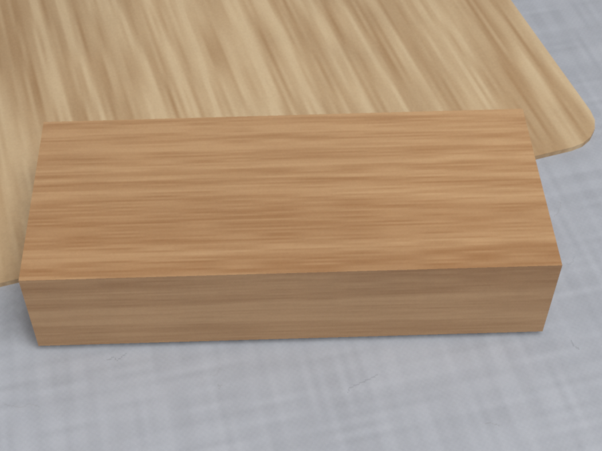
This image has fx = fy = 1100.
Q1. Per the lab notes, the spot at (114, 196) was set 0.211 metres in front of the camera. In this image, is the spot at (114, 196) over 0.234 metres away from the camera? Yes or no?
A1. No.

